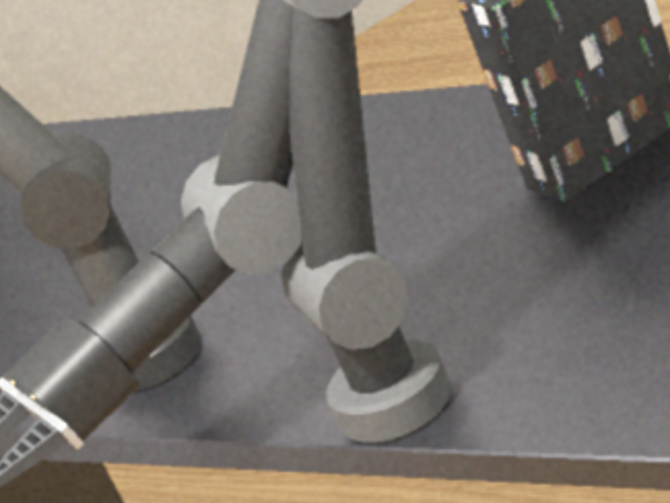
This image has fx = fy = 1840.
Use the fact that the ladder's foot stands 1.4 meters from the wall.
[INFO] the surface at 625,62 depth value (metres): 1.61
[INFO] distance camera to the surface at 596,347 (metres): 1.4
